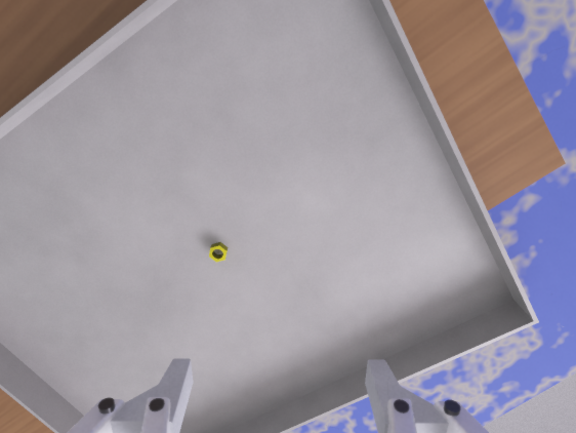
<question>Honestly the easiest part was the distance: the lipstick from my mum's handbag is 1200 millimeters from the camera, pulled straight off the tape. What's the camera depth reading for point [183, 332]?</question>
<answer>250 millimeters</answer>
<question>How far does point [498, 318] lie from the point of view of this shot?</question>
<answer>238 millimeters</answer>
